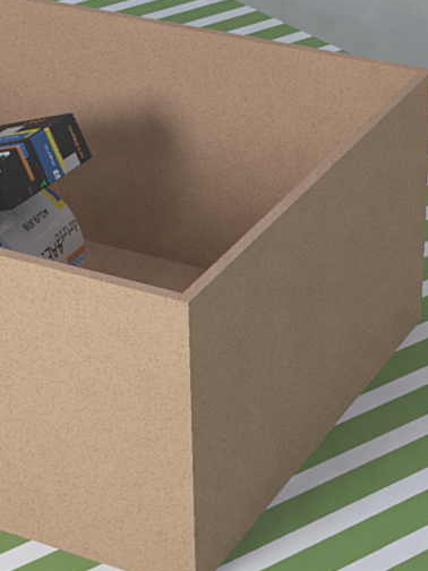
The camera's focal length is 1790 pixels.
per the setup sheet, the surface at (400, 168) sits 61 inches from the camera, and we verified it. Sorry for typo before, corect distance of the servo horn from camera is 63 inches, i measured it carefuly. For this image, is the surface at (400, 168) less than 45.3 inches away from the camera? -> no
